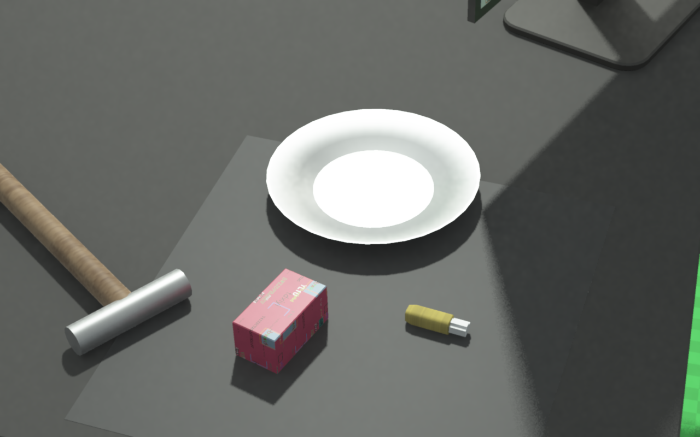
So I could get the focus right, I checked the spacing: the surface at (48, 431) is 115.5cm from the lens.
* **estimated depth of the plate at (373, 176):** 138cm
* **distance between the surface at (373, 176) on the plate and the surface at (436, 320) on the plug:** 21cm
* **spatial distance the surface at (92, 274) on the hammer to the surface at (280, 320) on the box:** 18.3cm
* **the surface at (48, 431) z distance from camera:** 115.5cm
